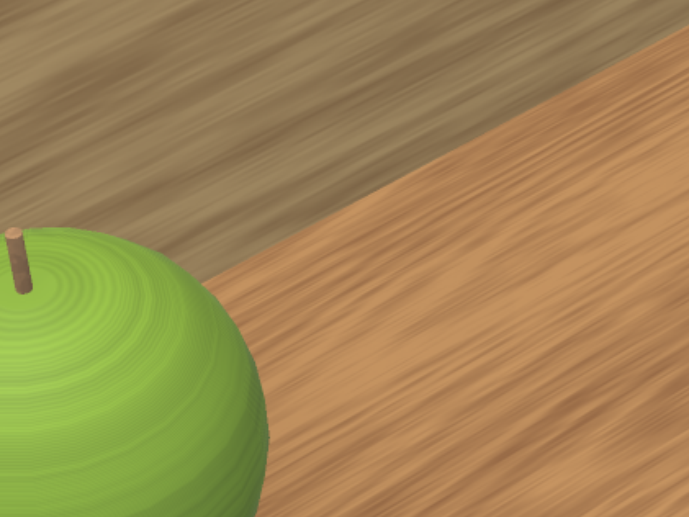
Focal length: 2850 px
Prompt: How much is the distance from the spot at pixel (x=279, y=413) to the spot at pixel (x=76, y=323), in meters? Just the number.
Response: 0.075

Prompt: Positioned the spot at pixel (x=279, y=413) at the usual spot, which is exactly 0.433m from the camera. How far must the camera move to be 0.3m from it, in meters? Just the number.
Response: 0.133

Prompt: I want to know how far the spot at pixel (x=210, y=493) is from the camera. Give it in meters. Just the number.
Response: 0.374

